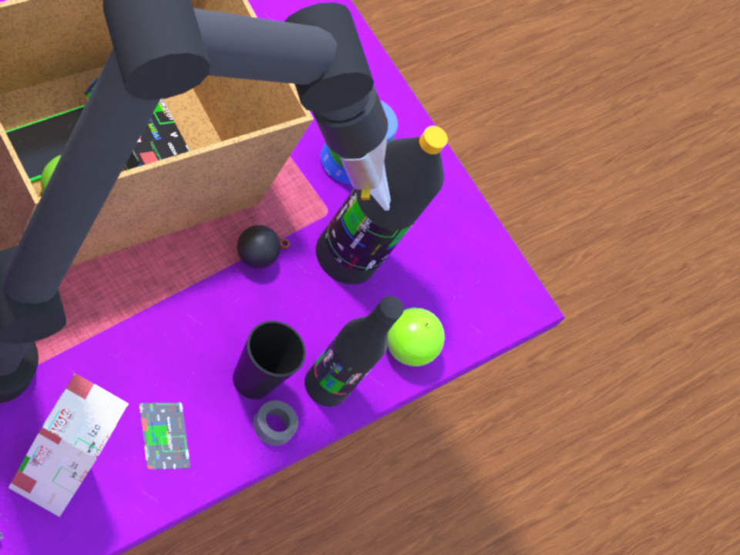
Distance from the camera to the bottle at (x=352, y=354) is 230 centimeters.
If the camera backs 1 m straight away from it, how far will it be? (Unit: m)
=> 3.3 m.
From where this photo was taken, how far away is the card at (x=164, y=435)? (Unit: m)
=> 2.32 m.
